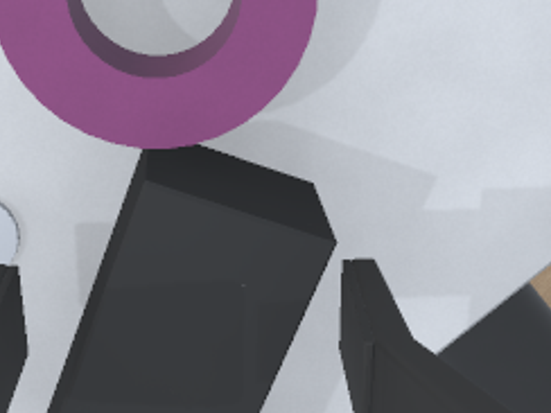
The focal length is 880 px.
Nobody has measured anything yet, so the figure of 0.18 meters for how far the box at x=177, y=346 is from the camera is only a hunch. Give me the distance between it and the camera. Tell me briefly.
0.171 meters or so.
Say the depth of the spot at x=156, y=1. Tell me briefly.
Roughly 0.177 meters from the viewpoint.
